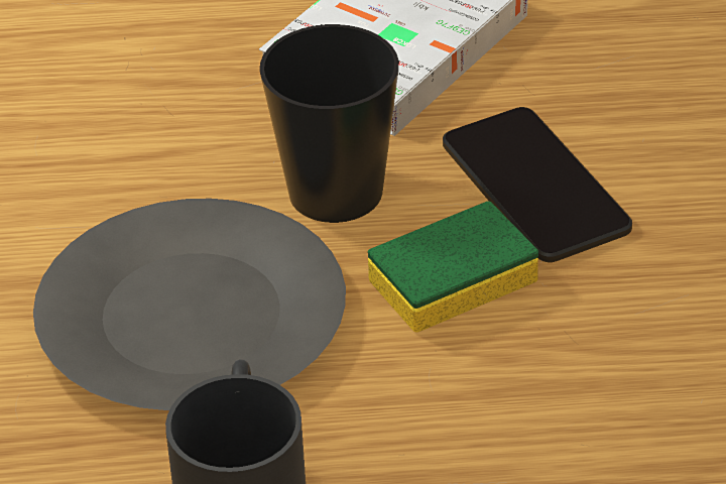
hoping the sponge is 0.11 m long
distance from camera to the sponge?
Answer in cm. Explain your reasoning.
True span ~ 9.9 cm
Edge pixels: (382, 295), (522, 235)
Apparent span = sqrt((522 - 382)**2 + (295 - 235)**2) = 152 px
Focal length ~ 2440 px
Distance = focal length * true span / apparent span = 2440 * 9.9 / 152 = 158.9 cm
